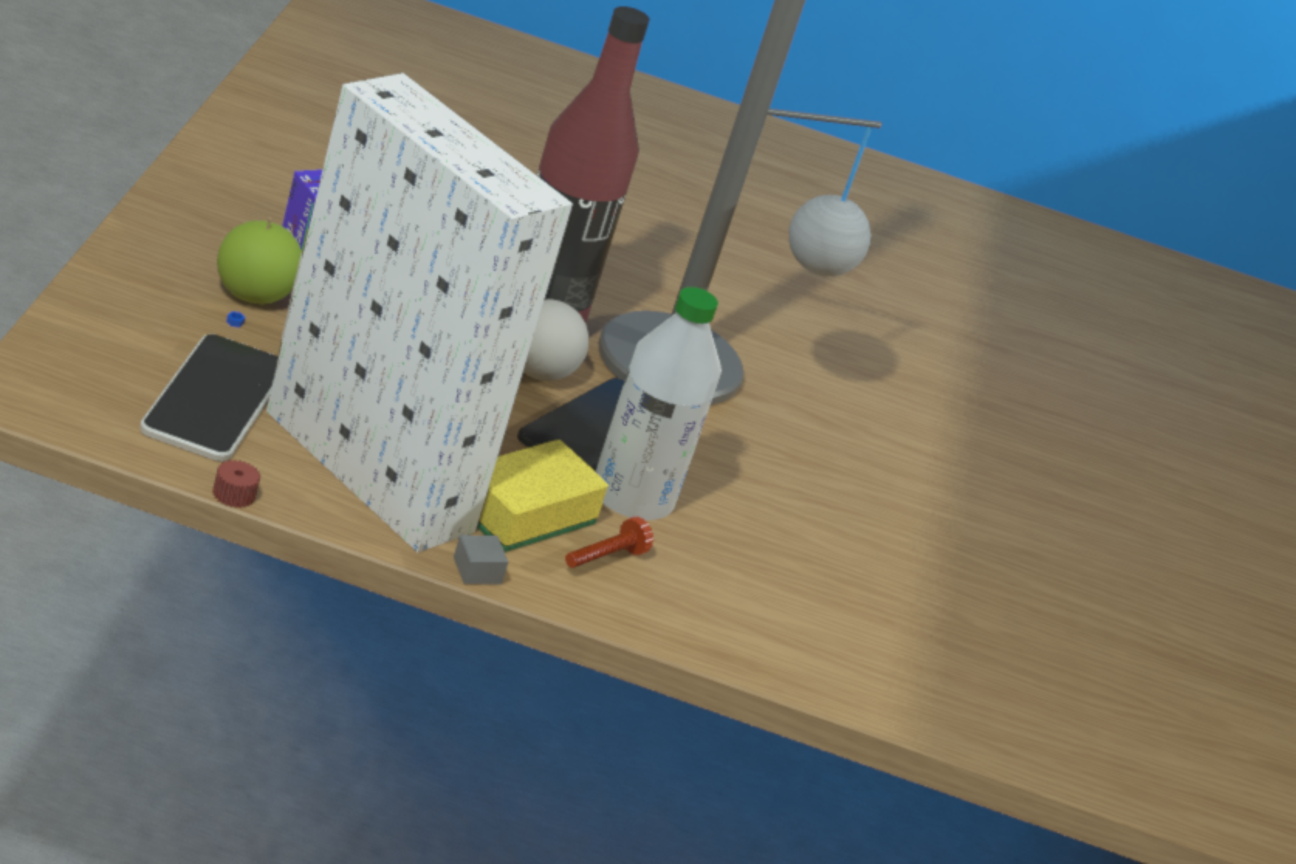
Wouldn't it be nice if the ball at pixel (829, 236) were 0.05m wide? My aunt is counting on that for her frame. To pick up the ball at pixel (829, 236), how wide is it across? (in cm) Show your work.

Depth ≈ 201.2 cm
Edge pixels: (788, 236), (869, 236)
Apparent size = 869 - 788 = 81 px
Focal length ≈ 2490 px
Physical size = depth * apparent size / focal length = 201.2 * 81 / 2490 = 6.5 cm
